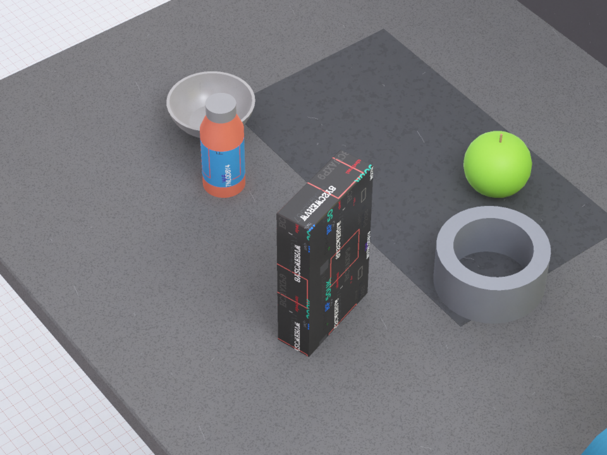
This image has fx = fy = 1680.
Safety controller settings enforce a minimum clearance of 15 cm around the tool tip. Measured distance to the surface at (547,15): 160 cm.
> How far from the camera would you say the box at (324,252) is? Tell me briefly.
The distance from the camera to the box at (324,252) is 109 cm.
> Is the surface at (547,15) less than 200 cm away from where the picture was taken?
yep
